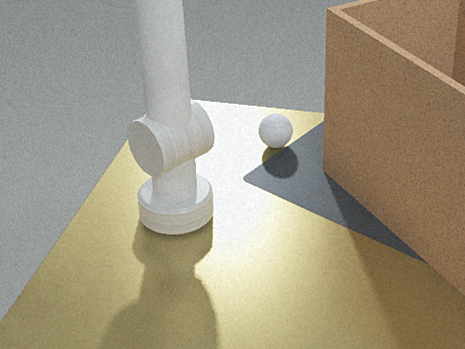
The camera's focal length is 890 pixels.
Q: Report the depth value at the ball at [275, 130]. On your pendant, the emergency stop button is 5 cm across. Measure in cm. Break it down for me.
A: Real size ≈ 4.3 cm
Edge pixels: (258, 130), (292, 130)
Size in pixels = 292 − 258 = 34 px
Distance from the camera = focal length × real size / size in pixels = 890 × 4.3 / 34 = 112.6 cm
